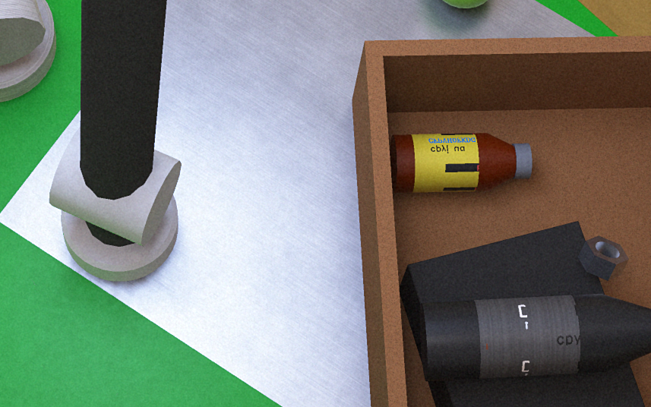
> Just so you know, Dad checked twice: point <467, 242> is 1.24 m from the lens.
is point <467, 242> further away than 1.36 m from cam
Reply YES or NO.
NO
